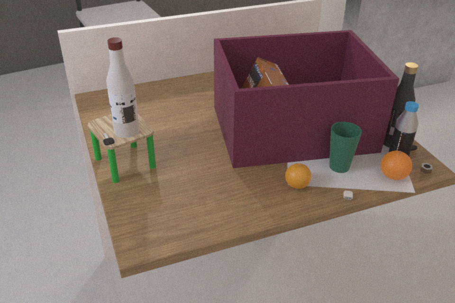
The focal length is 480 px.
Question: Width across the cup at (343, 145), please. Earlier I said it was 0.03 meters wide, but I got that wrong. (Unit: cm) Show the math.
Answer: Depth ~ 117.1 cm
Edges: (330, 143), (355, 151)
Apparent size = sqrt((355 - 330)**2 + (151 - 143)**2) = 26 px
Real size = depth * apparent size / focal length = 117.1 * 26 / 480 = 6.3 cm
